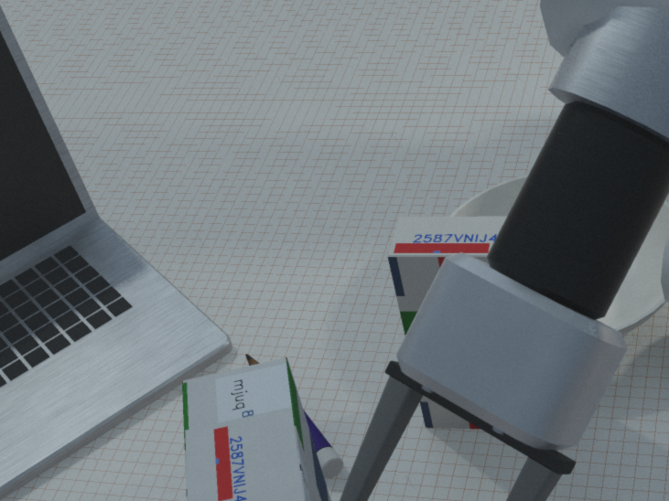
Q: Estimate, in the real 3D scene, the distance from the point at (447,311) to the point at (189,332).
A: 0.545 metres.
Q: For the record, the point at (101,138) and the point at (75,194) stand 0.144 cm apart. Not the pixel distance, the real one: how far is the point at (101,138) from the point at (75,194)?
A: 0.144 cm can't be right. It looks like about 0.144 metres.
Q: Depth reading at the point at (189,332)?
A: 1.049 metres.
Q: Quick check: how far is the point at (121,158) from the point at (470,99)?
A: 0.332 metres.
